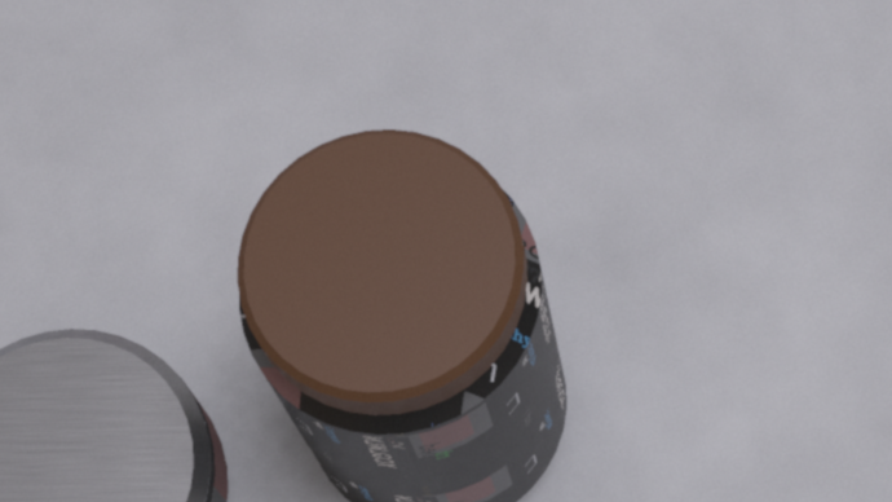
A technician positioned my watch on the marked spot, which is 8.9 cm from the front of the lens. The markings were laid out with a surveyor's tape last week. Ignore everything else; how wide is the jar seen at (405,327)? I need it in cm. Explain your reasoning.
Depth ≈ 60.3 cm
Edge pixels: (283, 407), (536, 250)
Span in the image = √((536 − 283)² + (407 − 250)²) = 298 px
Focal length ≈ 2410 px
True span = depth × span in the image / focal length = 60.3 × 298 / 2410 = 7.5 cm
